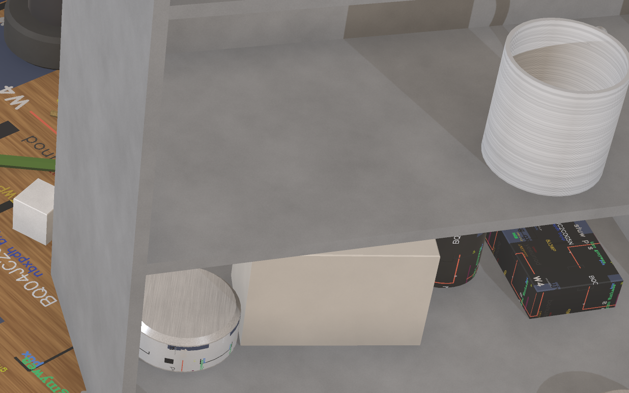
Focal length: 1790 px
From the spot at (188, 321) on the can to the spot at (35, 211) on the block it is 174 mm.
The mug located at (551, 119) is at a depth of 1169 mm.
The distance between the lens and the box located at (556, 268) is 1401 mm.
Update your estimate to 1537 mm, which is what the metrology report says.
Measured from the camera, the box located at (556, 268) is 1537 mm away.
